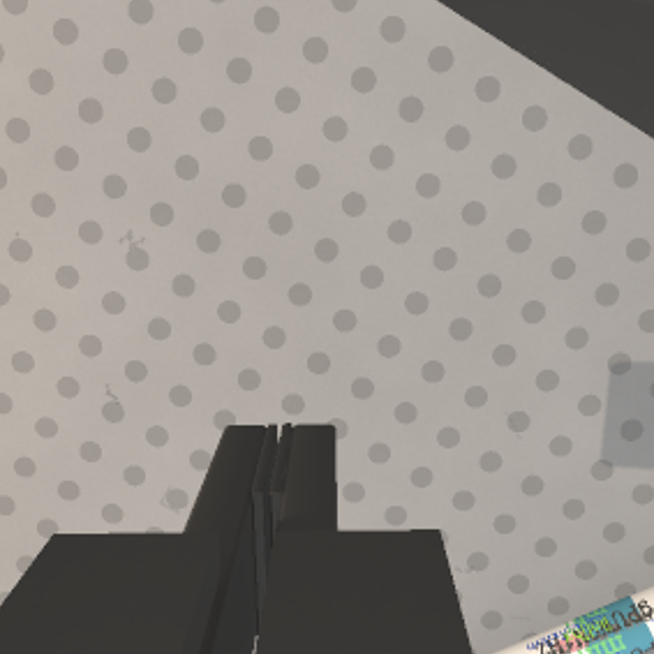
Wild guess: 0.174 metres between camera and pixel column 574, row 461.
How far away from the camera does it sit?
About 0.142 metres
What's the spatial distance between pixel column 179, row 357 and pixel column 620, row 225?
About 0.1 metres
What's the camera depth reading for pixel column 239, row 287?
About 0.134 metres
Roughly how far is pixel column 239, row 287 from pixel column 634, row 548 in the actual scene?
About 0.11 metres
